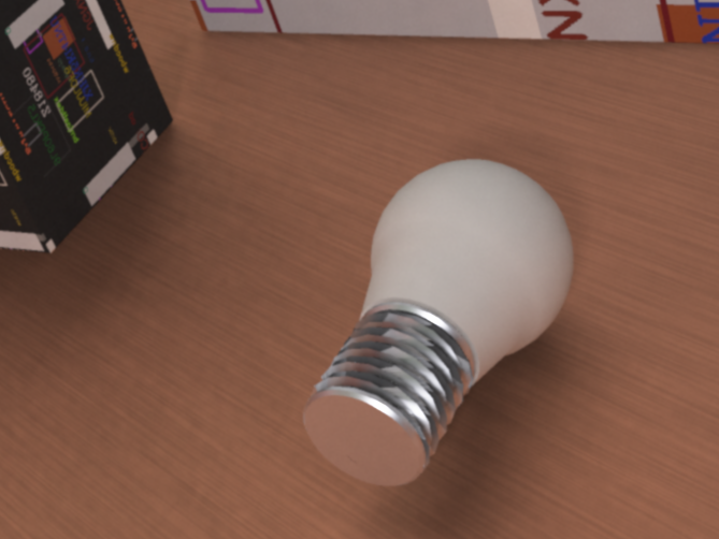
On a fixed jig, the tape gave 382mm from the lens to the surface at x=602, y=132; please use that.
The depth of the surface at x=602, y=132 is 382mm.
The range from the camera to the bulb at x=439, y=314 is 294mm.
